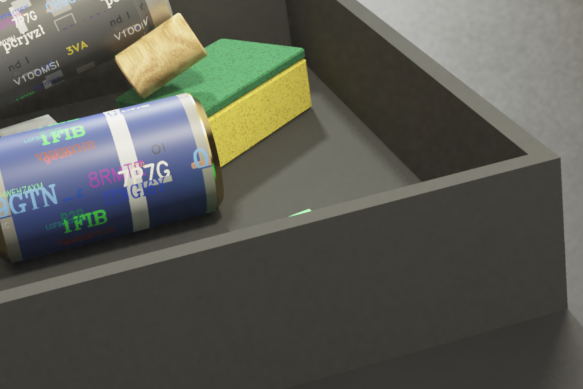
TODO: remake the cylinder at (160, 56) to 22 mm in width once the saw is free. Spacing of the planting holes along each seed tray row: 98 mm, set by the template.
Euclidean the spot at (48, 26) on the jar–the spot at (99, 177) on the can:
123 mm
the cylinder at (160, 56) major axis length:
46 mm
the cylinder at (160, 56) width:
29 mm
